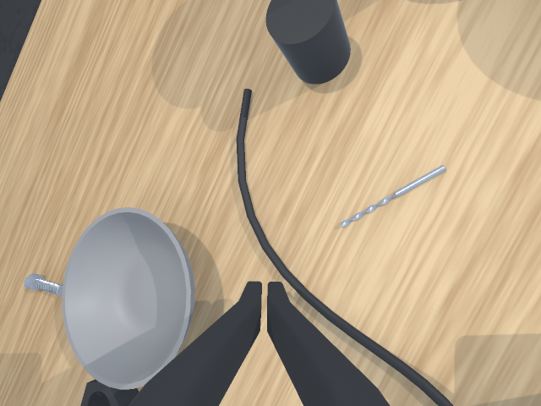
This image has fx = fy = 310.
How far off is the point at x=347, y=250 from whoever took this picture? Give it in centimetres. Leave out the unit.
16.6
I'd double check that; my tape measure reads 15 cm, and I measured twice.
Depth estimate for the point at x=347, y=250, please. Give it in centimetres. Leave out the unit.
15
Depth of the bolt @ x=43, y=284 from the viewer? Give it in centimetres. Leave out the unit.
22.4
